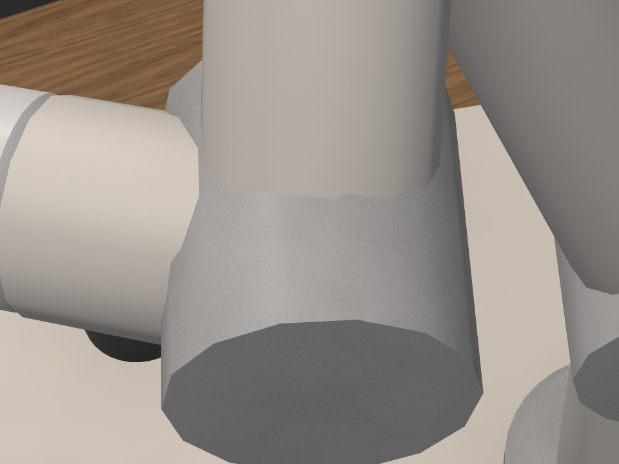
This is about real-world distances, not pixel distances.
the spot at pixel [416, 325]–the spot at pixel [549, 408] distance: 37.1 centimeters
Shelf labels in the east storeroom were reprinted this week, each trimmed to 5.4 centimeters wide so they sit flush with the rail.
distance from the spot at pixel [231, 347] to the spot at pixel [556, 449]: 37.2 centimeters
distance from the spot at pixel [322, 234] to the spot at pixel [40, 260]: 7.3 centimeters
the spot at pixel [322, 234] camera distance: 44.1 centimeters
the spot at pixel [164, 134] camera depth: 47.3 centimeters
